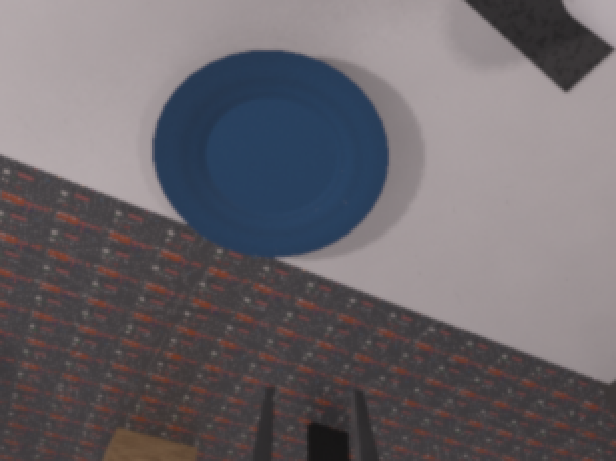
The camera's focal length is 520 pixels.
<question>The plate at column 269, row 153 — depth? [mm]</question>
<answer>~425 millimeters</answer>
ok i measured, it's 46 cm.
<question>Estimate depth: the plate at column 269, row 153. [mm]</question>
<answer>460 millimeters</answer>
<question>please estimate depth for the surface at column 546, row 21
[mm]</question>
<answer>~399 millimeters</answer>
